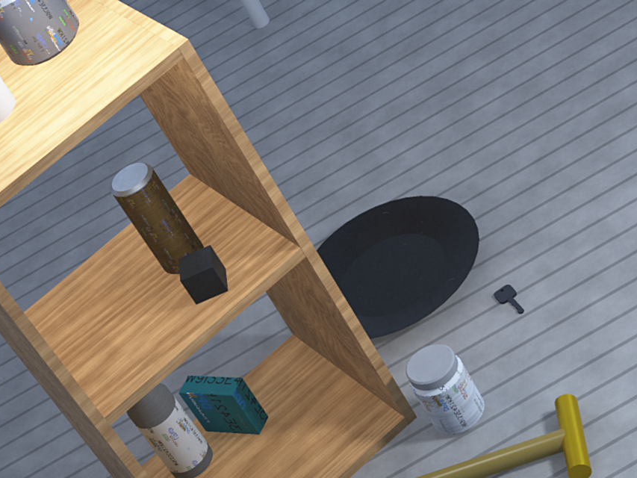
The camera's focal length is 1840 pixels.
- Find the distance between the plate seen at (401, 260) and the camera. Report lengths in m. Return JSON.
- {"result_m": 2.44}
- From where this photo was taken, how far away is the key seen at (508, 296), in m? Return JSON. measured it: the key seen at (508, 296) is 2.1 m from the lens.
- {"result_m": 2.1}
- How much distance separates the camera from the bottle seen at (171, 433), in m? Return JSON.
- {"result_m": 2.05}
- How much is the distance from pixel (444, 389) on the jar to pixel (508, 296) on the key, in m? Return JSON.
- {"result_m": 0.21}
